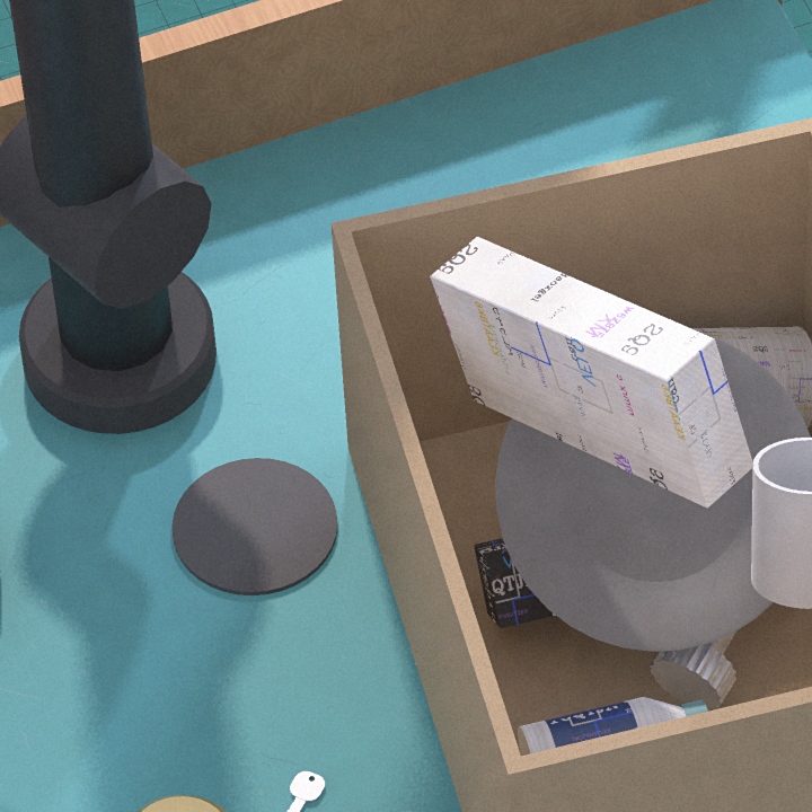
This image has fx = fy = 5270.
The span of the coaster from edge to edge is 0.1 meters.
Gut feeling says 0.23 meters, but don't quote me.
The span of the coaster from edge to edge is 0.1 meters.
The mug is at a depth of 3.01 meters.
